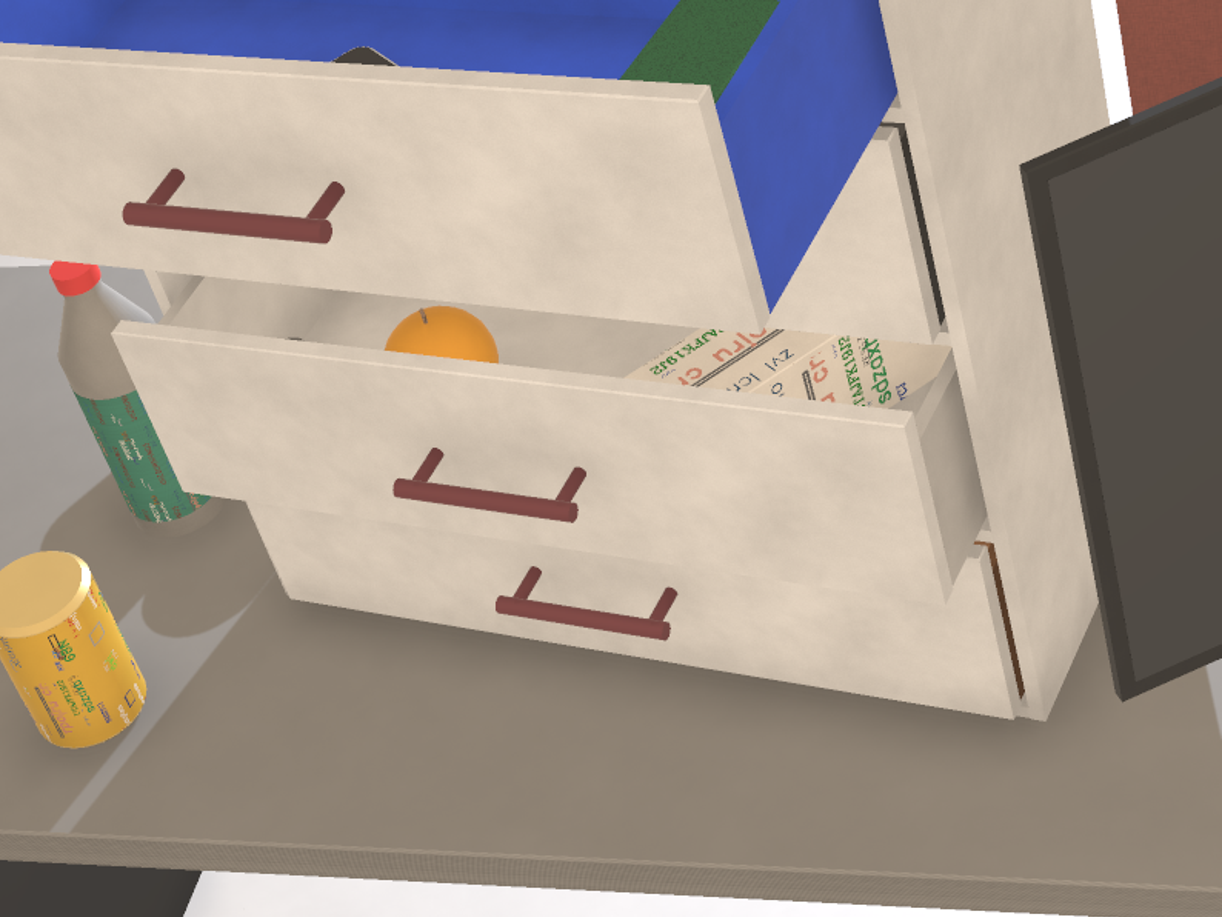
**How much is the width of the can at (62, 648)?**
0.07 m

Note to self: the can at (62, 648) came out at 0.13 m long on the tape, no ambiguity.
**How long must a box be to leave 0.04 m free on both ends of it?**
0.21 m

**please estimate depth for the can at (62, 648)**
1.9 m

